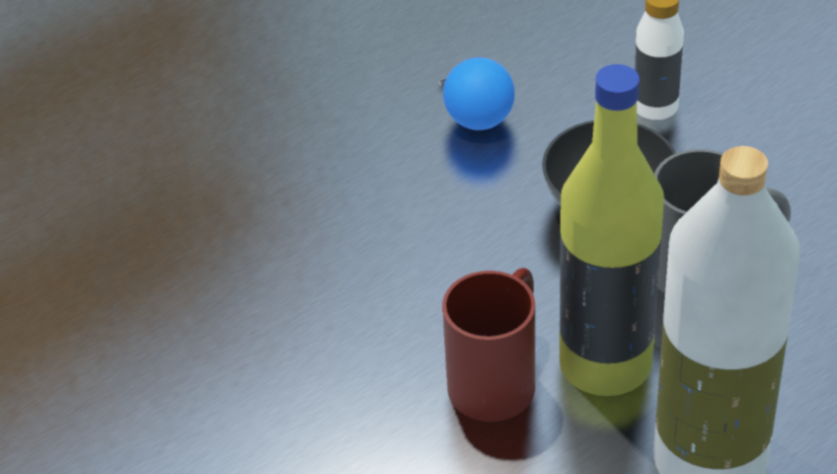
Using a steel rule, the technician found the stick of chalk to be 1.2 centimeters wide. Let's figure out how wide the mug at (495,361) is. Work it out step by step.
Depth ≈ 133.6 cm
Edge pixels: (444, 347), (534, 343)
Size in pixels = √((534 - 444)² + (347 - 343)²) = 90 px
Focal length ≈ 1730 px
Real size = depth × size in pixels / focal length = 133.6 × 90 / 1730 = 7.0 cm
